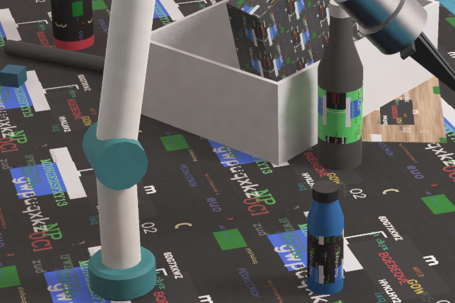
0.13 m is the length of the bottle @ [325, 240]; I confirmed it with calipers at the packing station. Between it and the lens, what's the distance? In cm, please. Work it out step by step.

Actual size = 13.0 cm (your figure)
Edge pixels: (325, 180), (325, 294)
Apparent size = 294 - 180 = 114 px
Focal length ≈ 1450 px
Distance from the camera = focal length × actual size / apparent size = 1450 × 13.0 / 114 = 165.4 cm
